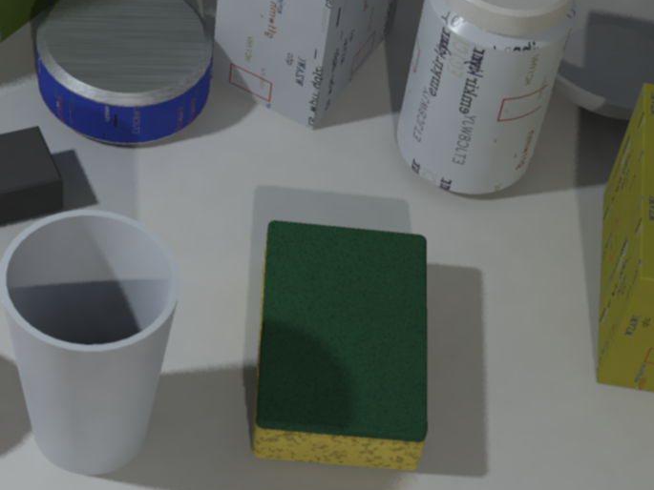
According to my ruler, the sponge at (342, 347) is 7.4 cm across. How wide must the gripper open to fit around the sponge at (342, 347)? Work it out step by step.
Actual size ≈ 7.4 cm (your figure)
No estimate is needed, so the answer is 7.4 cm.
